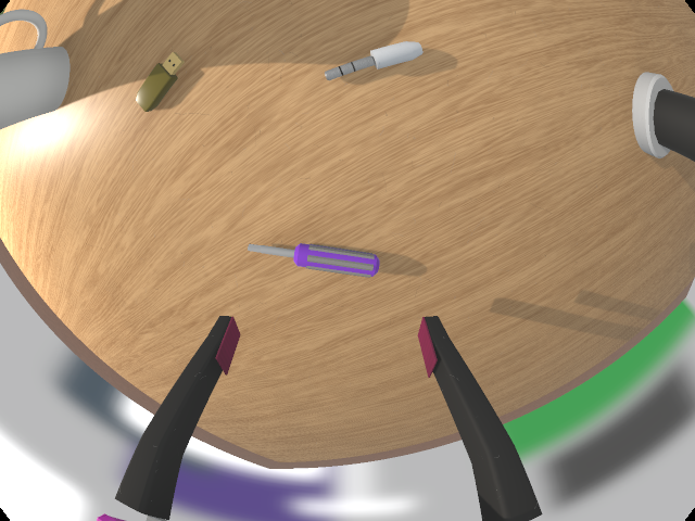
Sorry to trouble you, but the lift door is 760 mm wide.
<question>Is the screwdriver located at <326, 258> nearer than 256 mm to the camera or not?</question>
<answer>yes</answer>
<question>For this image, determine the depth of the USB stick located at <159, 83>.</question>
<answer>Along the camera's viewing axis, the USB stick located at <159, 83> is 116 mm out.</answer>
